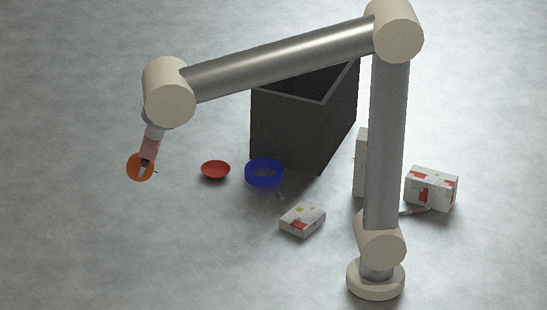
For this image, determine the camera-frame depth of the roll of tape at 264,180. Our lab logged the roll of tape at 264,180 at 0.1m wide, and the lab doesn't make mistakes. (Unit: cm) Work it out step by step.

True size = 10.0 cm (from the question)
Opposite edges: (244, 172), (283, 172)
Size in pixels = 283 − 244 = 39 px
Focal length ≈ 1350 px
Distance from the camera = focal length × true size ÷ size in pixels = 1350 × 10.0 ÷ 39 = 346.2 cm
